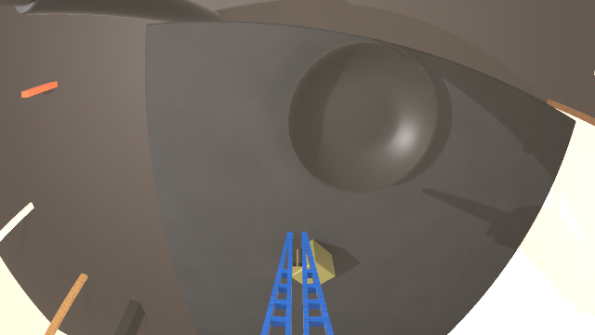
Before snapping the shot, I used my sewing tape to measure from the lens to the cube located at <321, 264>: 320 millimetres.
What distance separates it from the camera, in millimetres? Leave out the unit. 320
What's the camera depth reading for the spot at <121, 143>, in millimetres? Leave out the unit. 1287
